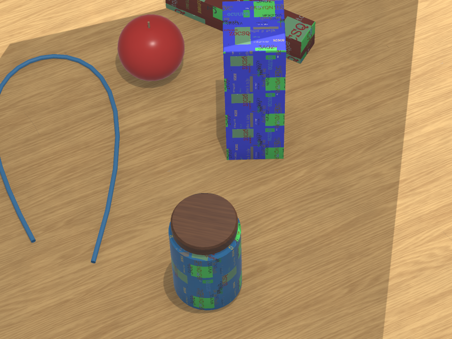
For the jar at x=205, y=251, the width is 0.08 m.
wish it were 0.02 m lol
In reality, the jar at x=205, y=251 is 0.08 m wide.
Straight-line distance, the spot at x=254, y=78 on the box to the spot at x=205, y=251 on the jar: 0.22 m.
